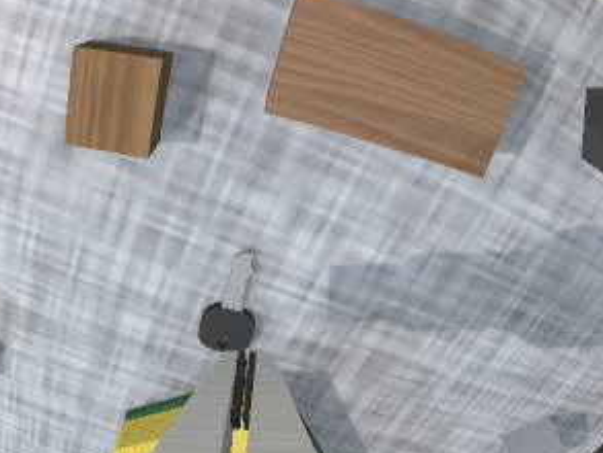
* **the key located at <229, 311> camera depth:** 19 cm
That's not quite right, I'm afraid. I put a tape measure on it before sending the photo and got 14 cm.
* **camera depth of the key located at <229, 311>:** 14 cm
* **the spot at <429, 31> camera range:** 9 cm
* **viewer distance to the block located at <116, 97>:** 10 cm
